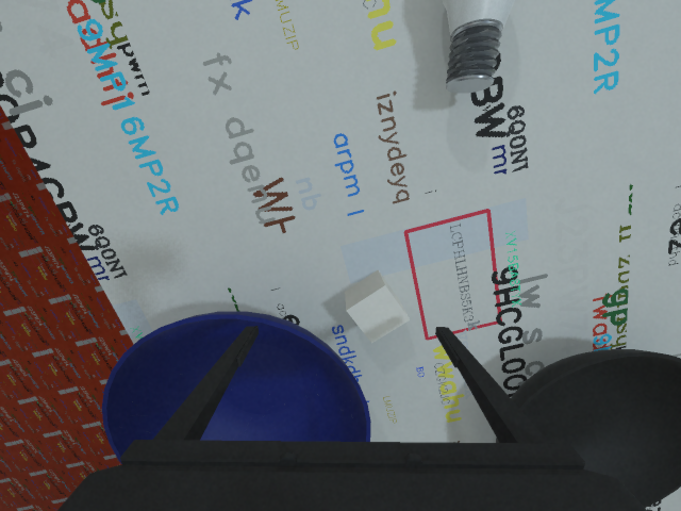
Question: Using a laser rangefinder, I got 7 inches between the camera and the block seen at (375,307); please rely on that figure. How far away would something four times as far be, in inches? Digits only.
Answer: 28

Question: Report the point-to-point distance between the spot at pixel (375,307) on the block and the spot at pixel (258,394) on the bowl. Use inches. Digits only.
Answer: 5.5

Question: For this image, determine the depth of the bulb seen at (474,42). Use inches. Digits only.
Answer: 5.4

